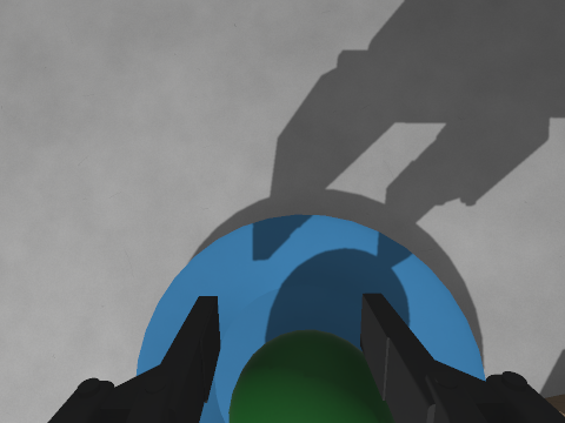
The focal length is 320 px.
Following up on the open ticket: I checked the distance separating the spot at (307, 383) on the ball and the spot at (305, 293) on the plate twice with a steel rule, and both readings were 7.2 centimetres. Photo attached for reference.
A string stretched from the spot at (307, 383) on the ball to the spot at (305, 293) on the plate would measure 7.2 centimetres.
